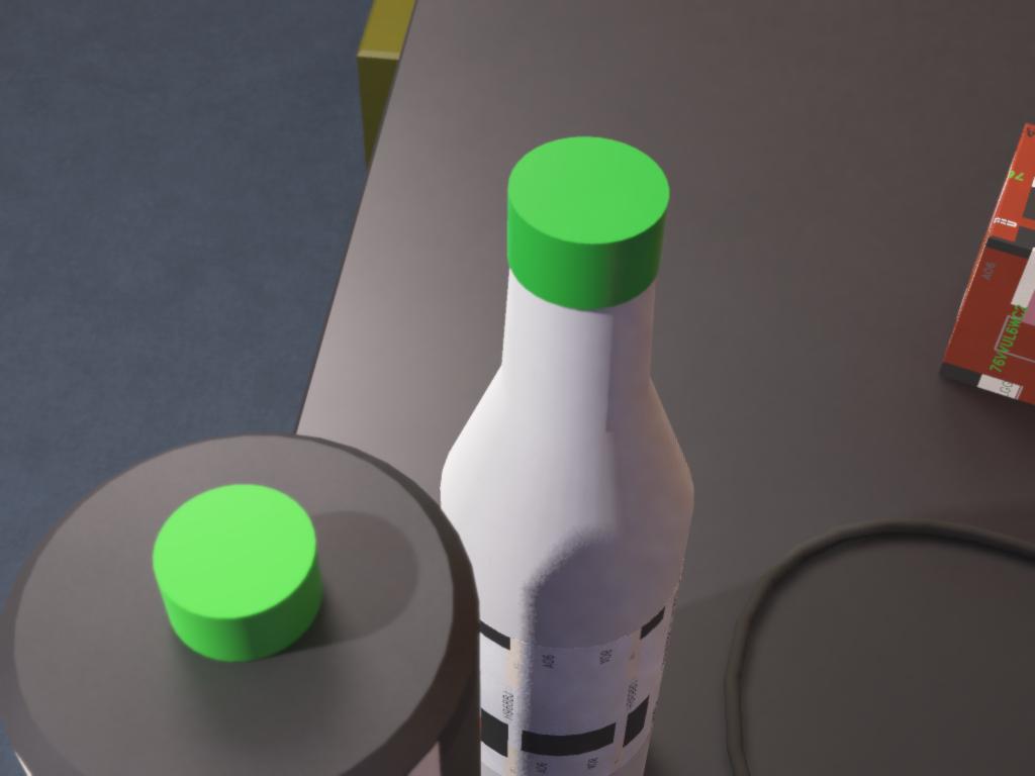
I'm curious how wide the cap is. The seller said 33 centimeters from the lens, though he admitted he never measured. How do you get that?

Distance ~ 20.3 cm
Edge pixels: (163, 597), (316, 548)
Size in the image = sqrt((316 - 163)**2 + (597 - 548)**2) = 161 px
Focal length ~ 1400 px
Real size = distance * size in the image / focal length = 20.3 * 161 / 1400 = 2.3 cm
